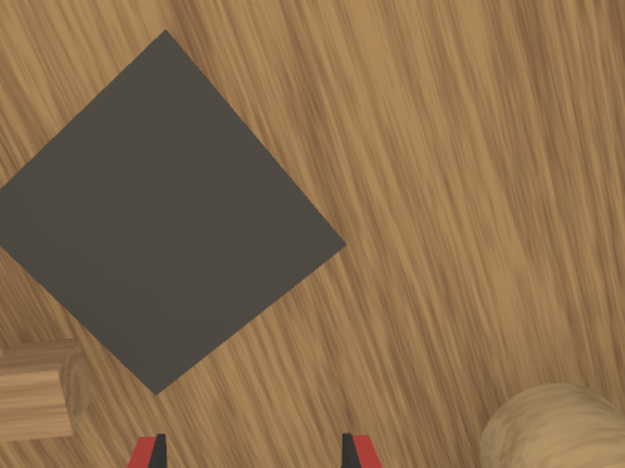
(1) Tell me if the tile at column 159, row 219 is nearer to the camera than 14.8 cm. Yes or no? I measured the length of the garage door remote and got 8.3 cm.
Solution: No.
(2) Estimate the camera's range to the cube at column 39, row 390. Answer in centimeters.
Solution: 18.2 cm.
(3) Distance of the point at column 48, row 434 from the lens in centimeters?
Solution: 18.6 cm.
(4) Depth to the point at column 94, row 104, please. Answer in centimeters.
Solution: 18.3 cm.
